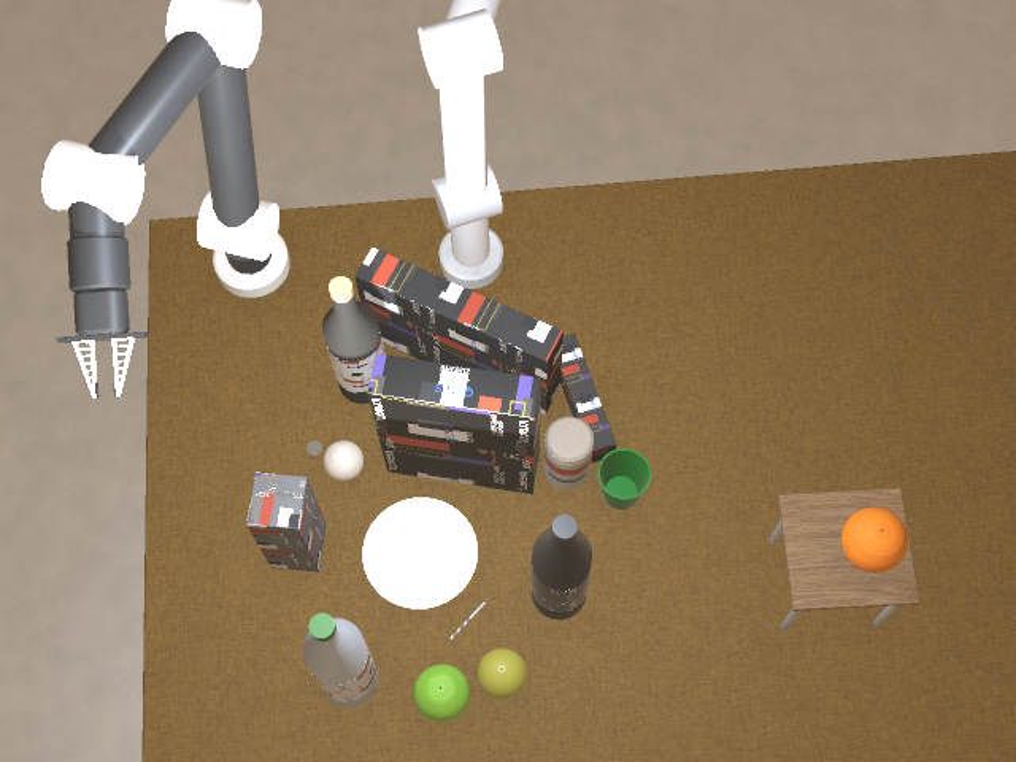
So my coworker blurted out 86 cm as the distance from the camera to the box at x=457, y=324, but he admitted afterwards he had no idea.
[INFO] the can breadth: 6 cm.
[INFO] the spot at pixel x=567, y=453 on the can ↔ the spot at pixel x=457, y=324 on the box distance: 23 cm.
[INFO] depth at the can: 194 cm.
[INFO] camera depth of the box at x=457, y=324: 194 cm.
